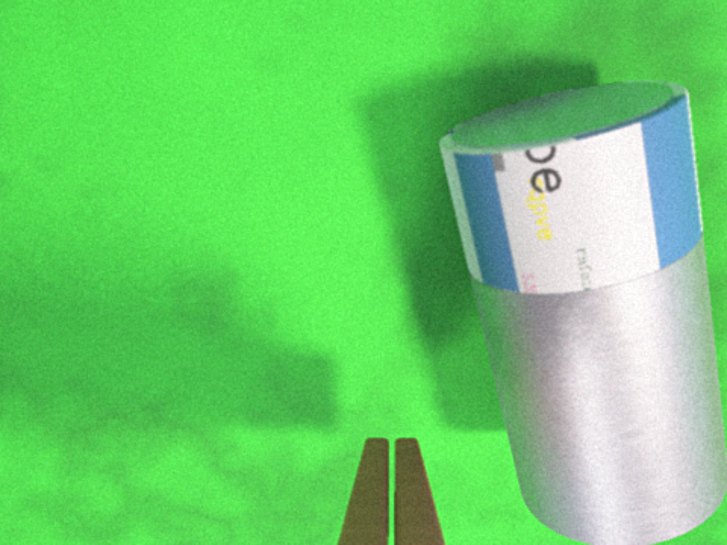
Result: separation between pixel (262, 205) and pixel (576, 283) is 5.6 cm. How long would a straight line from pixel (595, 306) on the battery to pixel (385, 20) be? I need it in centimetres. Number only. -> 5.4
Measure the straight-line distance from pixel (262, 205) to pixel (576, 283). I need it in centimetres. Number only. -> 5.6
